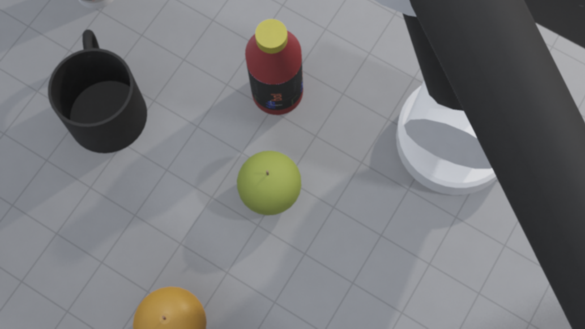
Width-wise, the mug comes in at 4.4 inches.
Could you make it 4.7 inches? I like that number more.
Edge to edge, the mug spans 4.4 inches.
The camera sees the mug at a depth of 40.1 inches.
